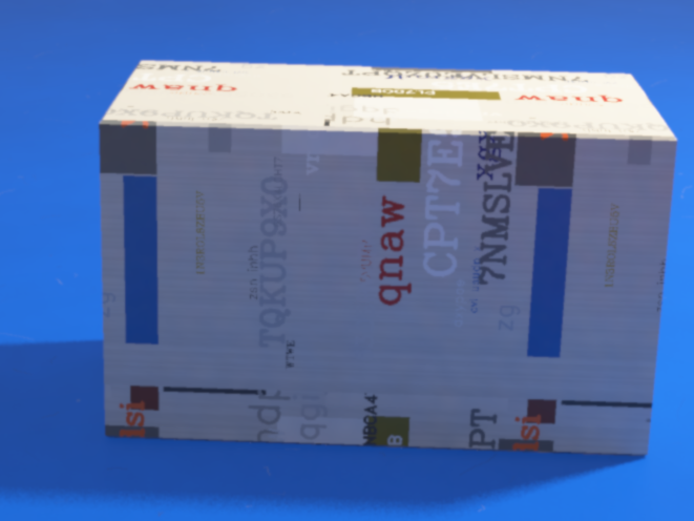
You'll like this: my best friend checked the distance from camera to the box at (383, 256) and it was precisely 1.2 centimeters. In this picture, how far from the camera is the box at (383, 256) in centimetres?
It looks closer to 37 centimeters, so I'd double-check that 1.2 centimeters.
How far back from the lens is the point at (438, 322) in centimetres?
roughly 37.4 centimeters
